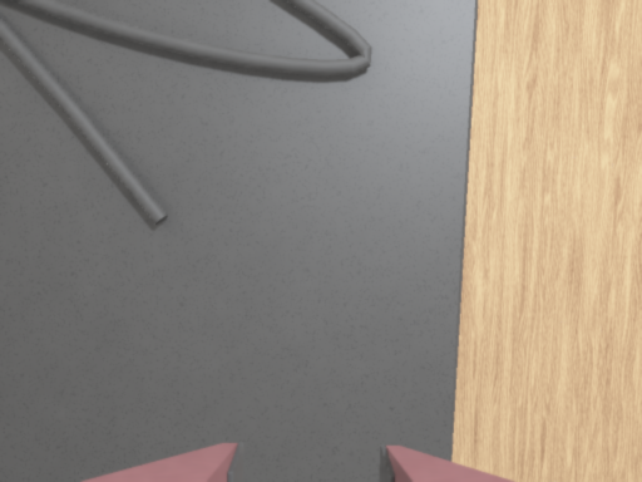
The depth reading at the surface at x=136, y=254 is 23.4 cm.
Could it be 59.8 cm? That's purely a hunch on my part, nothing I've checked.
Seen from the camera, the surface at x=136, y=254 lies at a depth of 23.4 cm.
